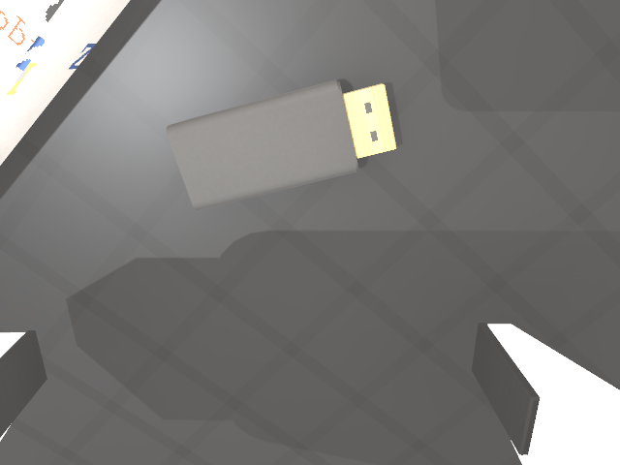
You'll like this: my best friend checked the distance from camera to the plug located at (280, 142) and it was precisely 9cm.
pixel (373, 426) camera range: 12cm
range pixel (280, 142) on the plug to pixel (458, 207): 4cm
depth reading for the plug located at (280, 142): 9cm
